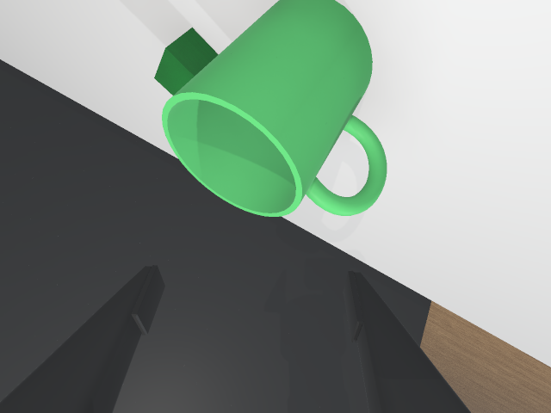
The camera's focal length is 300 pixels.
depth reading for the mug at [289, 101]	12 cm
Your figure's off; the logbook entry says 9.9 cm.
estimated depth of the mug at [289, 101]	9.9 cm
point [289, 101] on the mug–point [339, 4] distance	6.1 cm
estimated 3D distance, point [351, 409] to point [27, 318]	50 cm
